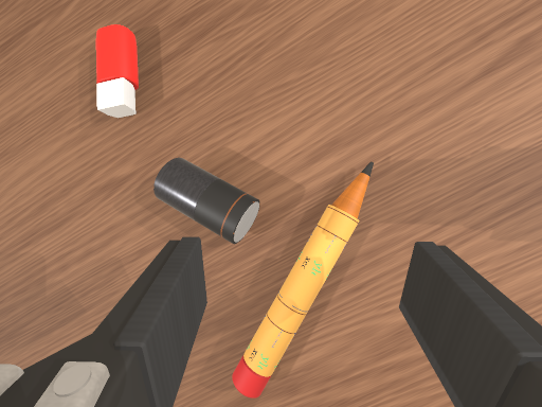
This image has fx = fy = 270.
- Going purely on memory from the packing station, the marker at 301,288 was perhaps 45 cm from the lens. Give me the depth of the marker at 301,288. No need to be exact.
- approximately 12 cm
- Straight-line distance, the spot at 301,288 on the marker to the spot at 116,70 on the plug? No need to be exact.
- approximately 16 cm
